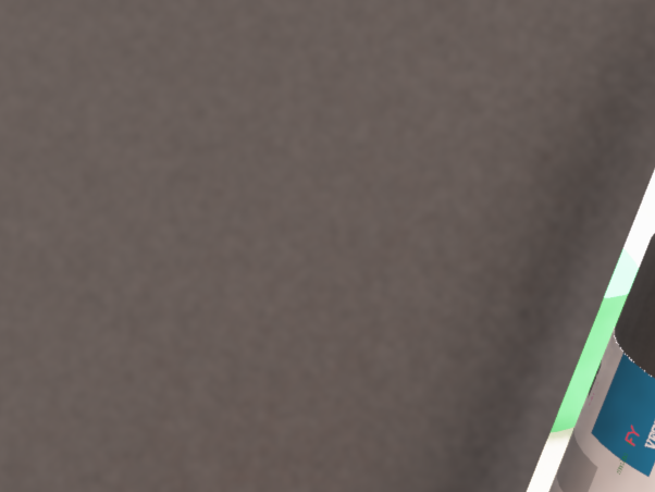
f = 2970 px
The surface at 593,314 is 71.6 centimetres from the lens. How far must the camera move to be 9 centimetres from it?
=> 62.6 centimetres
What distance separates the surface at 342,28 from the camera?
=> ~48.1 centimetres
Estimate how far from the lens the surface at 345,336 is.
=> ~55.3 centimetres
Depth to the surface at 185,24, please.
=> ~42.5 centimetres
